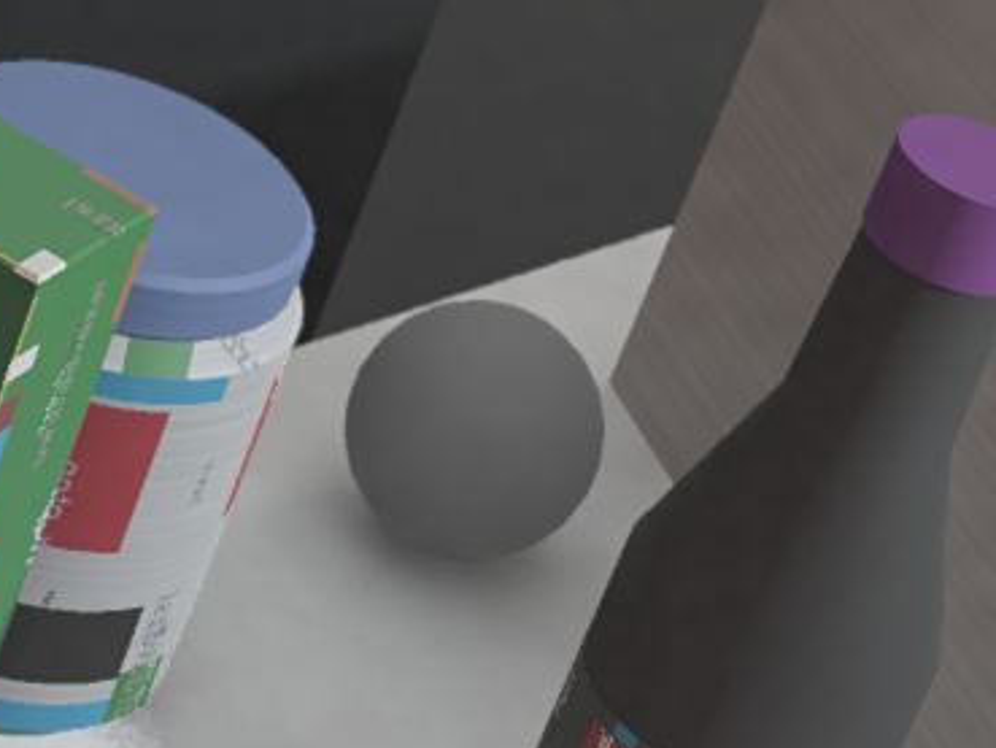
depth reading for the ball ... 1.2 meters
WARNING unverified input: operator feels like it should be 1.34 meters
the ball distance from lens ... 1.2 meters
